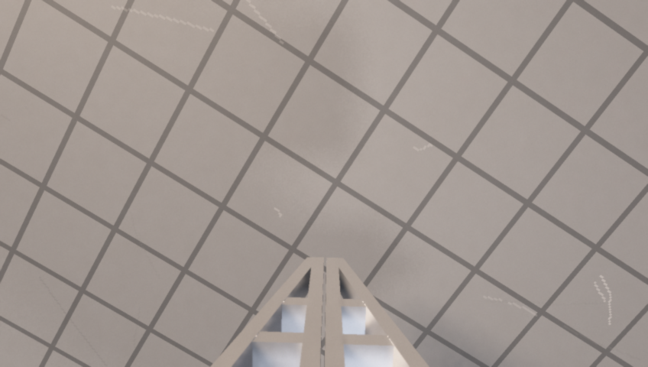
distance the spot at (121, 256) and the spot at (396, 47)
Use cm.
12.6 centimetres
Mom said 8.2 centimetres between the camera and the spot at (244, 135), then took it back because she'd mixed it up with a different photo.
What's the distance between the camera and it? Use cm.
14 centimetres
